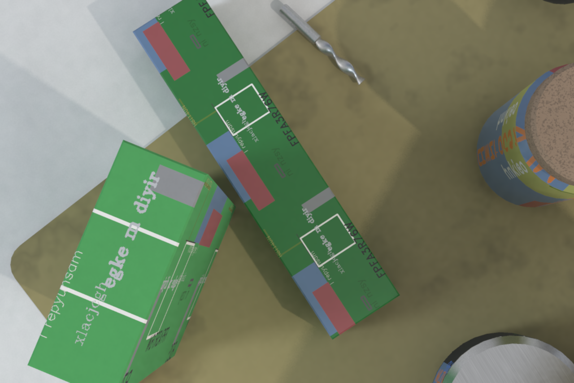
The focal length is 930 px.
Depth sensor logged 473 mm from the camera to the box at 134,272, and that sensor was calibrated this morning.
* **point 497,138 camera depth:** 648 mm
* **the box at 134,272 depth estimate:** 473 mm
